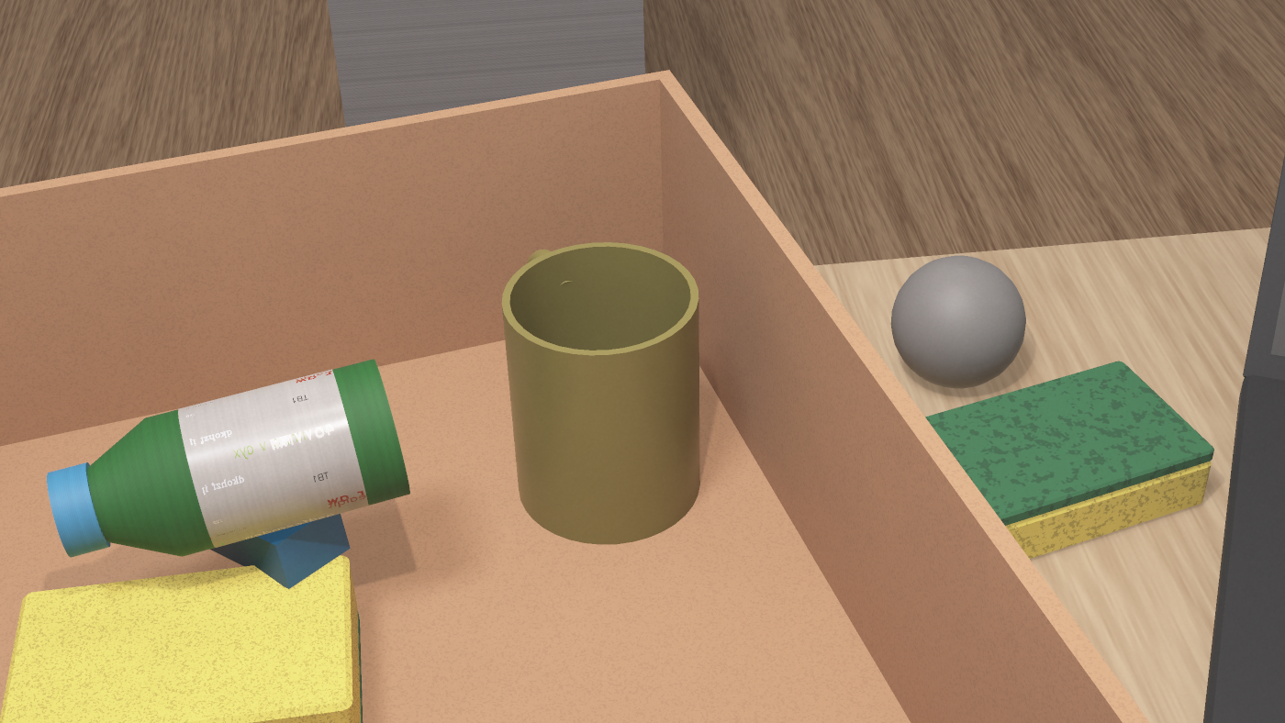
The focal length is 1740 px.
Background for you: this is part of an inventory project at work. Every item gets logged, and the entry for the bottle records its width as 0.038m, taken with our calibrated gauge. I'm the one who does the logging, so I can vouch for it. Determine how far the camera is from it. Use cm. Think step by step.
Real size = 3.8 cm (as stated)
Edge pixels: (205, 402), (242, 540)
Apparent size = √((242 - 205)² + (540 - 402)²) = 143 px
Depth = focal length × real size / apparent size = 1740 × 3.8 / 143 = 46.2 cm
